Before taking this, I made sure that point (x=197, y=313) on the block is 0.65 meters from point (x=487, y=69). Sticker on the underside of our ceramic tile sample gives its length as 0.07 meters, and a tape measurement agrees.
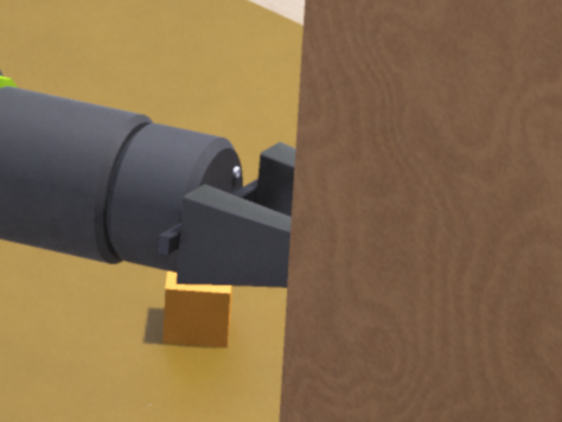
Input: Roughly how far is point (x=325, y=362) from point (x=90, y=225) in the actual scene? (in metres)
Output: 0.27
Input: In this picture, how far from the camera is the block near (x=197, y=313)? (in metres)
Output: 2.32
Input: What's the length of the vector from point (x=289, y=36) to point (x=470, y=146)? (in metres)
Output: 0.91
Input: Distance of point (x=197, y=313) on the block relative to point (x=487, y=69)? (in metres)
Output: 0.65
